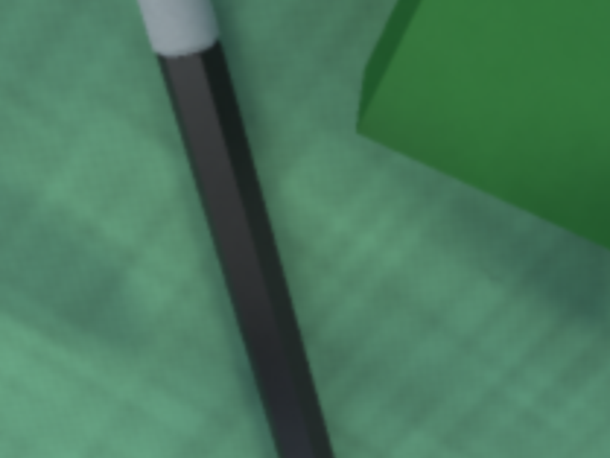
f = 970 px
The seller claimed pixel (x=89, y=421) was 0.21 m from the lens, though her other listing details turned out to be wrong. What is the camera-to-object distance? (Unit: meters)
around 0.164 metres
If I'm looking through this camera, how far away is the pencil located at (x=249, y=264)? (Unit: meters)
around 0.139 metres
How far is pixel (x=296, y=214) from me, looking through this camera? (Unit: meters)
around 0.145 metres
